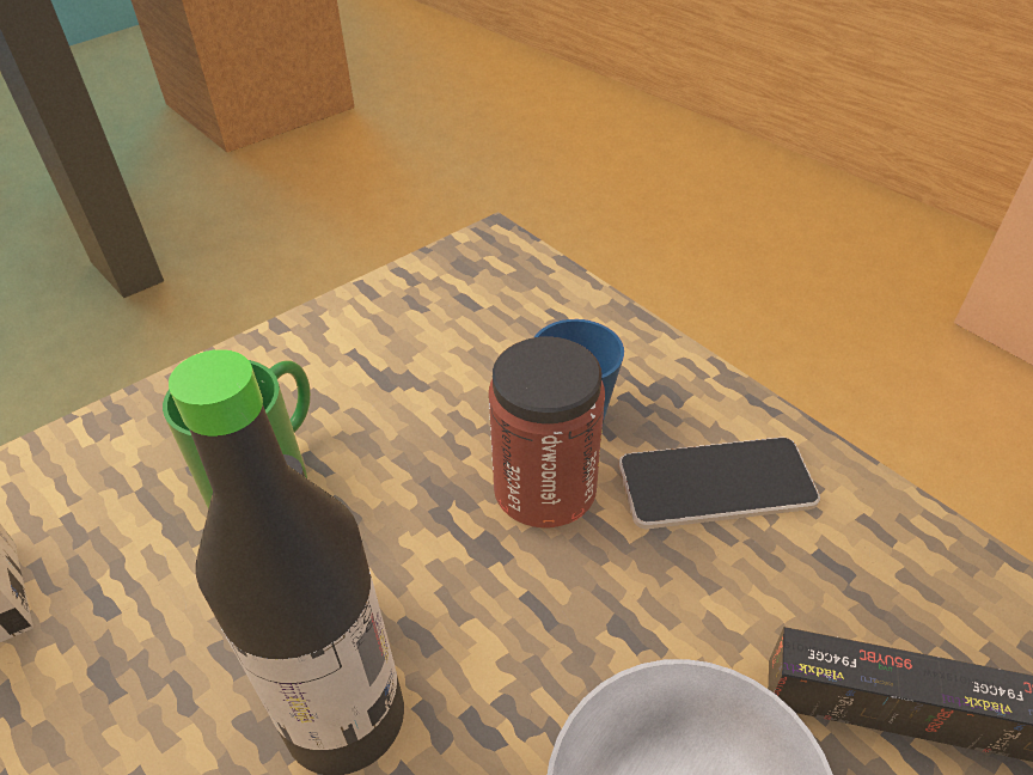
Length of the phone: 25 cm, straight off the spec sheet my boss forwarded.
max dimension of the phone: 25 cm
